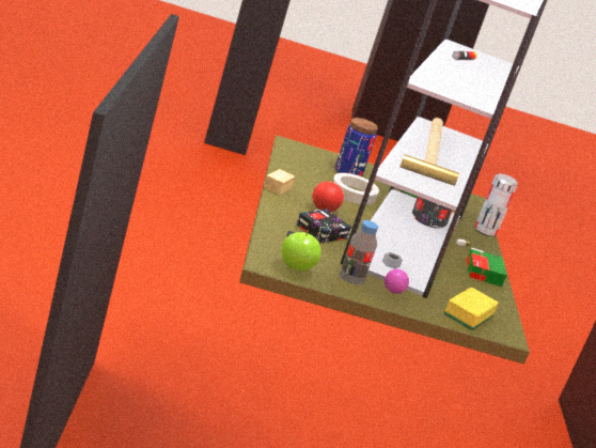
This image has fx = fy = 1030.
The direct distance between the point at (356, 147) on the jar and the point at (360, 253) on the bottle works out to 0.52 meters.
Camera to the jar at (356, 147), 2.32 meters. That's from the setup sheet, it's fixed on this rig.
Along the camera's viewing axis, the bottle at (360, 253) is 1.86 meters out.
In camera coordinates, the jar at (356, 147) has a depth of 2.32 meters.
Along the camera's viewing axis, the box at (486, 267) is 2.05 meters out.
